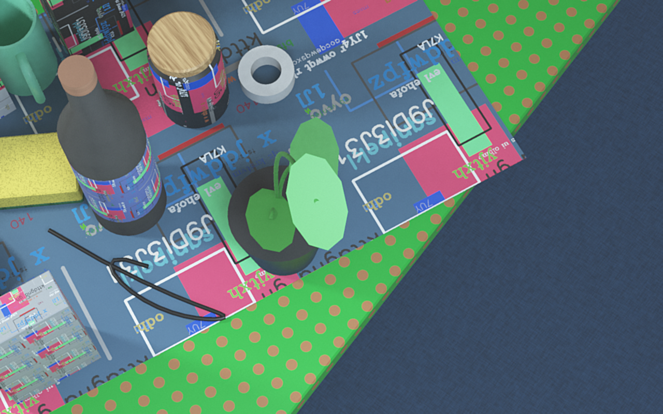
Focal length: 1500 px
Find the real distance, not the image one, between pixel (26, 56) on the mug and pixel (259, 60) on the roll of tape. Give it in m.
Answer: 0.24
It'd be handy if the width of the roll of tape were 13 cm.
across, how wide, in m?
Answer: 0.06
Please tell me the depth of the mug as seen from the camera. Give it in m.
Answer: 1.49
